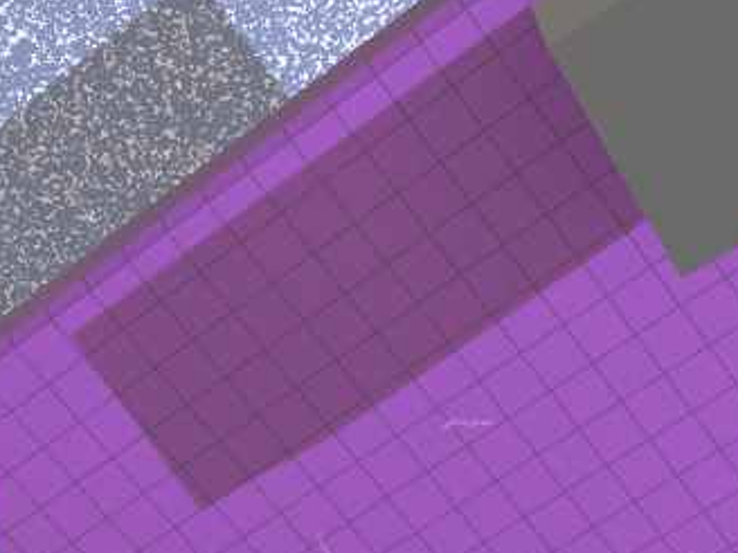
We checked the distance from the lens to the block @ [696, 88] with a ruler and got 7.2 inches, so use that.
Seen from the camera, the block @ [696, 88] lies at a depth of 7.2 inches.
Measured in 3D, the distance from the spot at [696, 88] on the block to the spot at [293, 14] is 29.1 inches.
